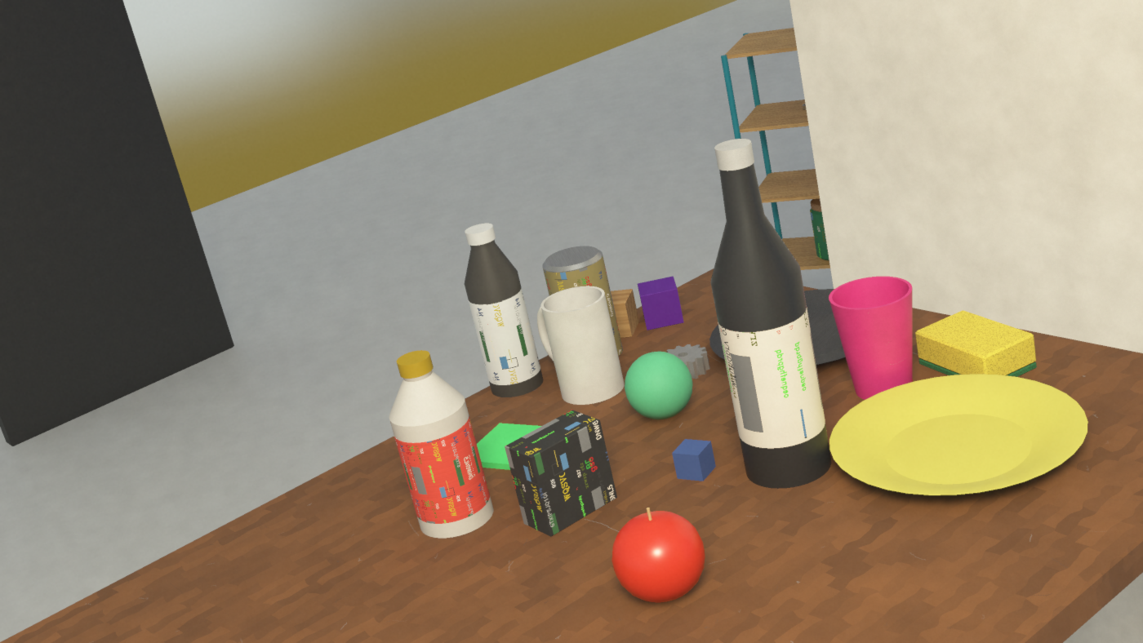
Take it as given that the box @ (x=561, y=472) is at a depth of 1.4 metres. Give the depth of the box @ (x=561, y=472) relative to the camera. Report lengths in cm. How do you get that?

Distance = 140.0 cm (as stated)
So the depth is 140.0 cm.
